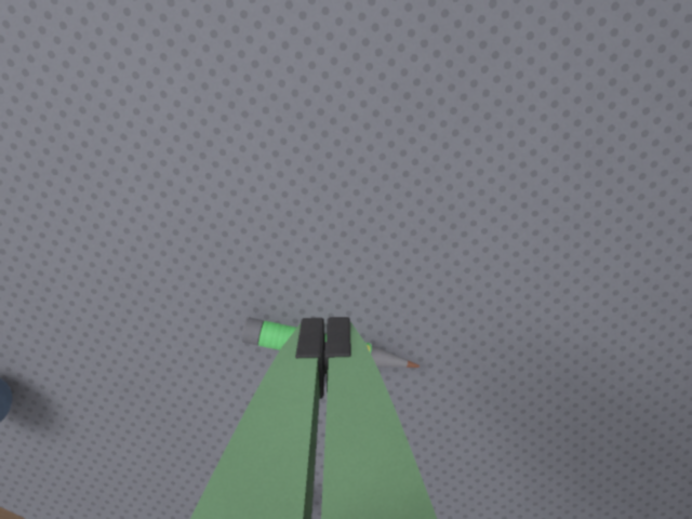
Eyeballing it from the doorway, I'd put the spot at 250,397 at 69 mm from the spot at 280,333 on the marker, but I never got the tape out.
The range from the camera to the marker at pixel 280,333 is 277 mm.
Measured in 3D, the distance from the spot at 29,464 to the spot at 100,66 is 299 mm.
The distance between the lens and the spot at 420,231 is 265 mm.
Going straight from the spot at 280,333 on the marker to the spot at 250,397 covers 66 mm.
